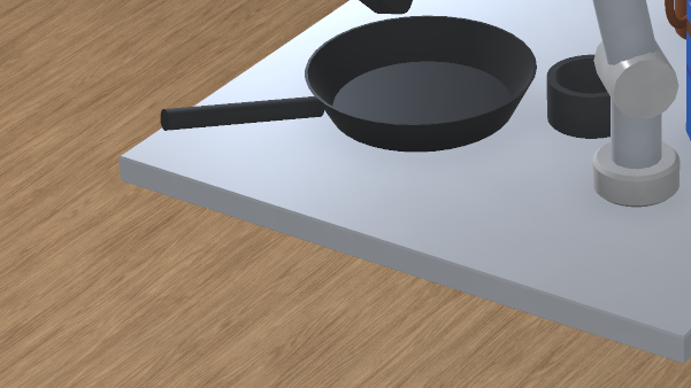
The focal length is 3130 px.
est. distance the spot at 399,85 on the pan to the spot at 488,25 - 0.12 meters
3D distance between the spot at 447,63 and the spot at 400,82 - 0.06 meters
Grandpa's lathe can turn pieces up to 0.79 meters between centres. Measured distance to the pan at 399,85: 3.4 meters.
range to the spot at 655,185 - 3.15 meters
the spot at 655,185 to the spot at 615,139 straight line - 0.06 meters
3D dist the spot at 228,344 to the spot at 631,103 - 1.7 meters
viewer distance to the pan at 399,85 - 3.4 meters
